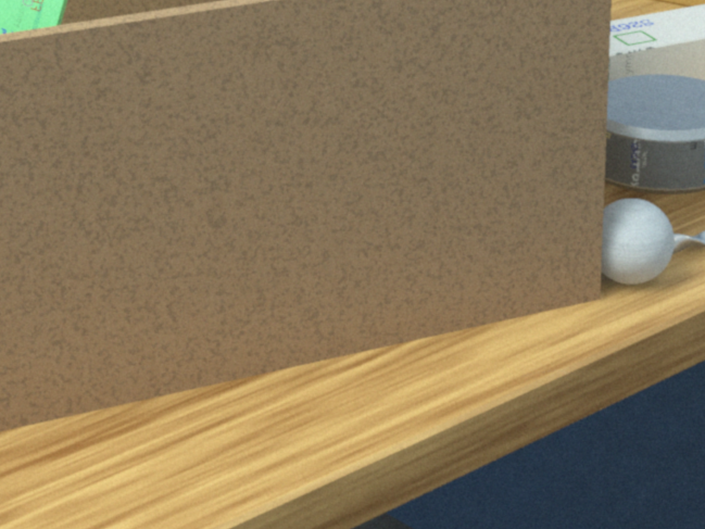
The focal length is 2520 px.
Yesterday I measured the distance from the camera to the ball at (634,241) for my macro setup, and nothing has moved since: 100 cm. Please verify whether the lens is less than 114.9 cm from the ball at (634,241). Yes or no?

yes

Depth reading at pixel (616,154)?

about 109.9 cm

